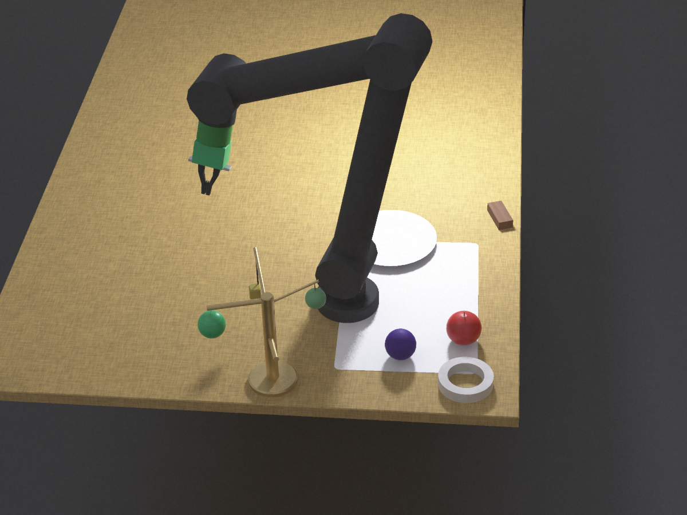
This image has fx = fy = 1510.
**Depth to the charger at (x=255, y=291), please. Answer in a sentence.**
Along the camera's viewing axis, the charger at (x=255, y=291) is 3.2m out.

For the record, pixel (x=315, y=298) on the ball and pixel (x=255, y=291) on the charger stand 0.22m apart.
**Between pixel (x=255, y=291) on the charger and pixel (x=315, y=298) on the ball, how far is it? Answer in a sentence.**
The segment joining pixel (x=315, y=298) on the ball and pixel (x=255, y=291) on the charger has a length of 0.22m.

